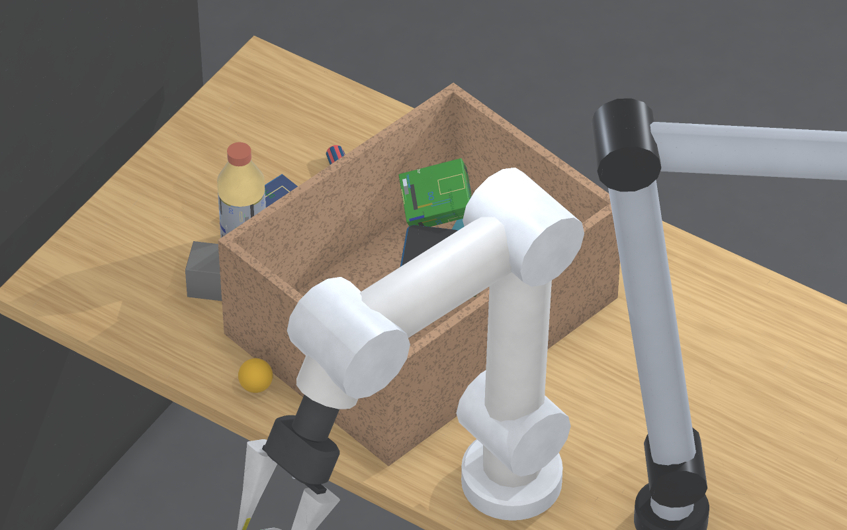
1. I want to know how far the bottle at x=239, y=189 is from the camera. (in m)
4.21 metres
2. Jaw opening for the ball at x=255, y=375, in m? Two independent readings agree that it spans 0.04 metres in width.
0.04 metres
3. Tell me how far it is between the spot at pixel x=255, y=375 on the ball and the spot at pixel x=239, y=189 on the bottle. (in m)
0.24 metres
